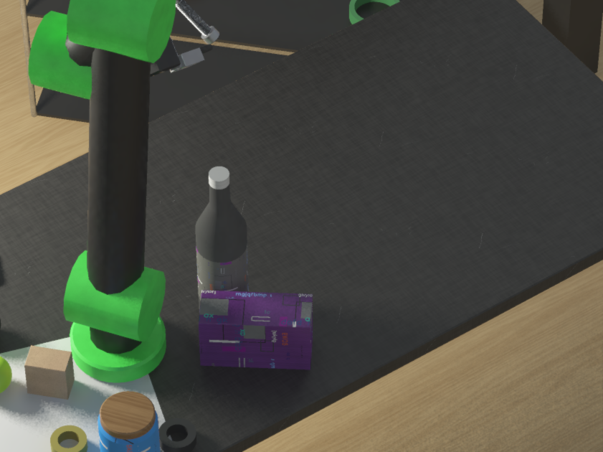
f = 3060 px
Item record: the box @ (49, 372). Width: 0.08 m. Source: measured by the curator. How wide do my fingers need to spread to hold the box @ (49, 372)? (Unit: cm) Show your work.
Real span = 8.0 cm (from the question)
There's nothing to calculate: the width is 8.0 cm.
